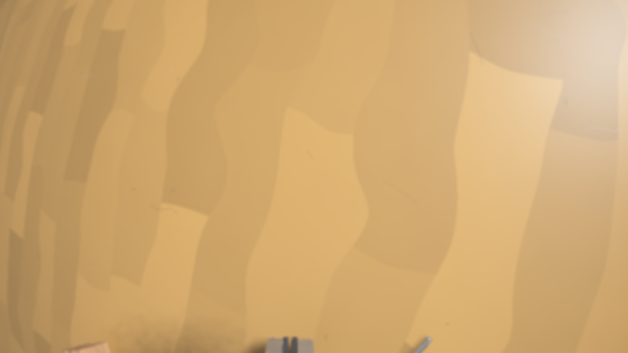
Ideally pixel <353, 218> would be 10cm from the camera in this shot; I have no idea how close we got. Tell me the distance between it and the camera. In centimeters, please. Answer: 13.7
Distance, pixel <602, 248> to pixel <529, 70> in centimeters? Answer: 7.7
